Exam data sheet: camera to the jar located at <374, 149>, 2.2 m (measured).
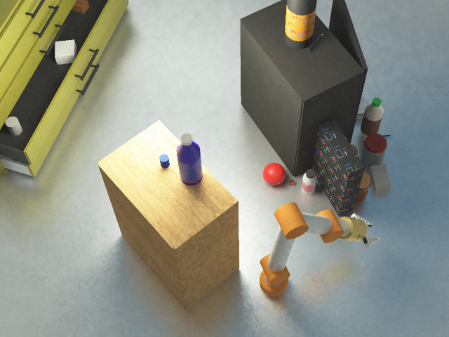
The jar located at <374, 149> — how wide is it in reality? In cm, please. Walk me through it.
Depth = 220.0 cm, as given
Opposite edges: (363, 145), (384, 153)
Span in the image = √((384 - 363)² + (153 - 145)²) = 22 px
Focal length ≈ 730 px
Physical span = depth × span in the image / focal length = 220.0 × 22 / 730 = 6.6 cm
